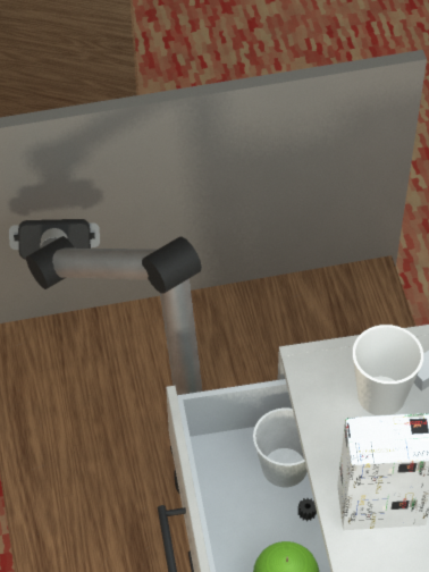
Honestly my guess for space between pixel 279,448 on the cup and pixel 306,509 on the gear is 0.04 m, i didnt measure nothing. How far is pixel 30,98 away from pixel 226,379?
0.97 m

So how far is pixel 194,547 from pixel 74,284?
0.75 m

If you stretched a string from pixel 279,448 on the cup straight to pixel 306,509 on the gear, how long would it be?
0.11 m

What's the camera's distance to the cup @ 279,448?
2.08 m

